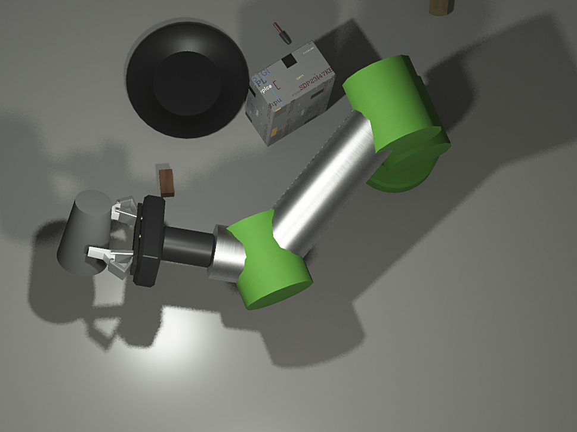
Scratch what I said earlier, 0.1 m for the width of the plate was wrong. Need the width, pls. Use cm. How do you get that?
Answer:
Distance ≈ 241.2 cm
Endpoints: (145, 39), (228, 122)
Size in pixels = √((228 − 145)² + (122 − 39)²) = 117 px
Focal length ≈ 1680 px
Physical size = distance × size in pixels ÷ focal length = 241.2 × 117 ÷ 1680 = 16.8 cm
